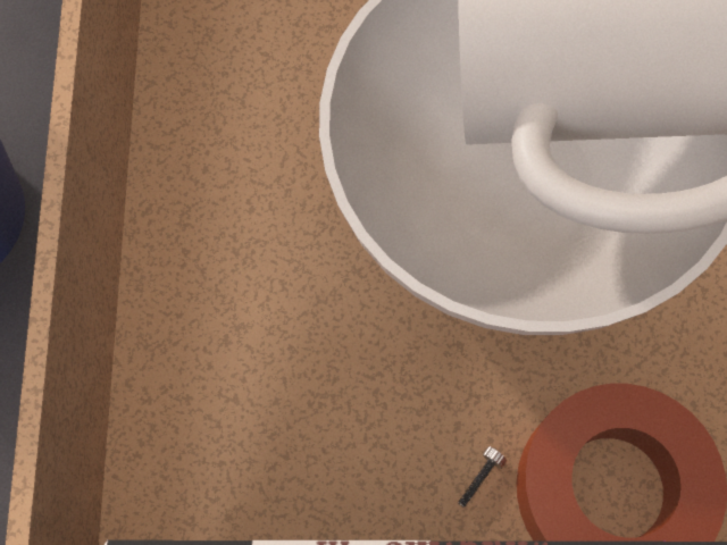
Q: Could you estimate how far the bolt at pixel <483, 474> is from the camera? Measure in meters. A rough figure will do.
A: 0.33
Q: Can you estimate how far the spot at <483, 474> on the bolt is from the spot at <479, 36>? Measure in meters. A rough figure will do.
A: 0.13
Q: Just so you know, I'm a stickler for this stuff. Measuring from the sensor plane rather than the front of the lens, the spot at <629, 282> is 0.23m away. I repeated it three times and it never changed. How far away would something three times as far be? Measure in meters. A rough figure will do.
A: 0.69
